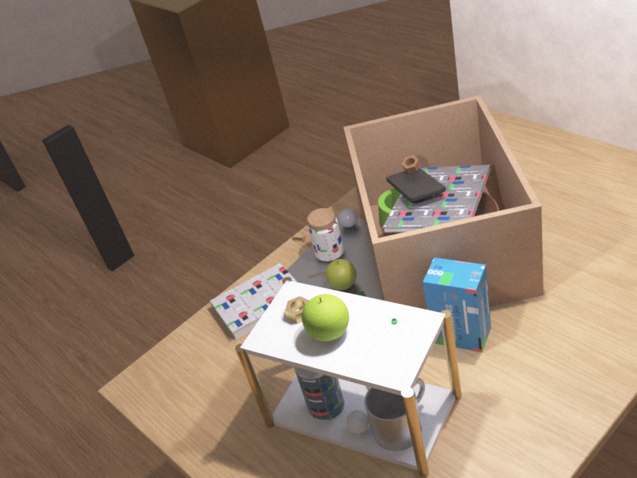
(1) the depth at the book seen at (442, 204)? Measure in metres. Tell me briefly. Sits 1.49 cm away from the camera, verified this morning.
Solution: That 1.49 cm doesn't fit this picture. I'd estimate 1.49 meters.
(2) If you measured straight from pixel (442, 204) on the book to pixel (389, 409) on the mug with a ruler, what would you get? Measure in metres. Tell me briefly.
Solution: They're about 0.41 meters apart.
